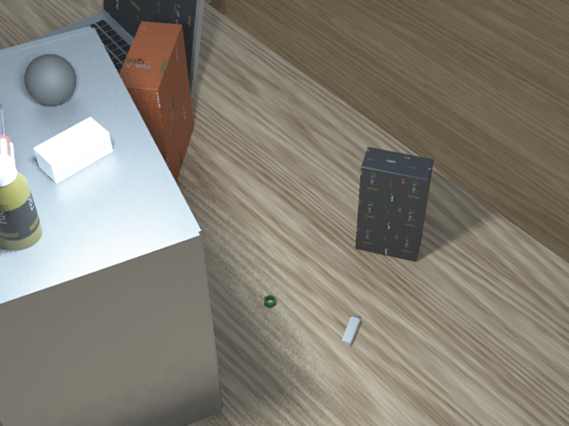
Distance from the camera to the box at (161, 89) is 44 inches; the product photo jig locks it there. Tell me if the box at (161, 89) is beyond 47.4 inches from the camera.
No.
